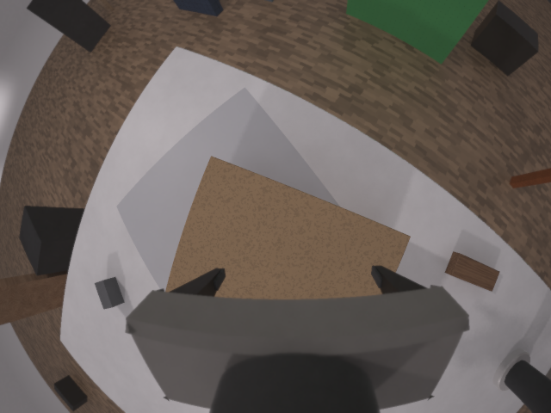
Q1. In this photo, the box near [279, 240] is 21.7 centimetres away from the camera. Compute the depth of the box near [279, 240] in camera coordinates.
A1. 21.7 centimetres.

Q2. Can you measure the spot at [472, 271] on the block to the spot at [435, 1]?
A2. Approximately 130.4 centimetres.

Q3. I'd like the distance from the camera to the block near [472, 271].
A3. Approximately 22.5 centimetres.

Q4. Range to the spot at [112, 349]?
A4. Approximately 34.2 centimetres.

